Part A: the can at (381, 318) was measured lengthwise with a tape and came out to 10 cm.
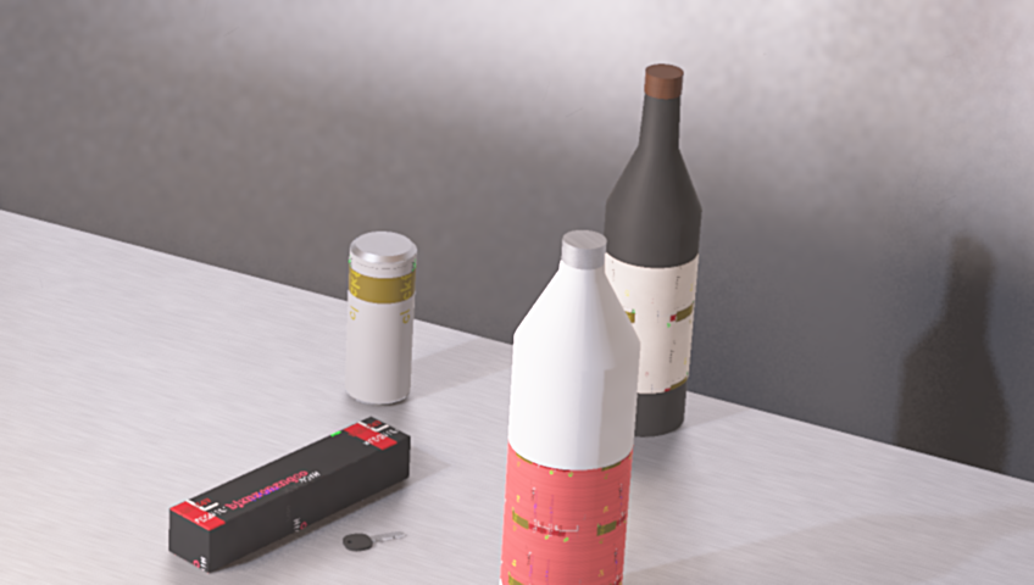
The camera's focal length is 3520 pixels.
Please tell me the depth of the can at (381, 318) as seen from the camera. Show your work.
Physical span ~ 10.0 cm, as given
Edges: (376, 405), (384, 232)
Span in the image = sqrt((384 - 376)**2 + (405 - 232)**2) = 173 px
Distance from the camera = focal length * physical span / span in the image = 3520 * 10.0 / 173 = 203.5 cm
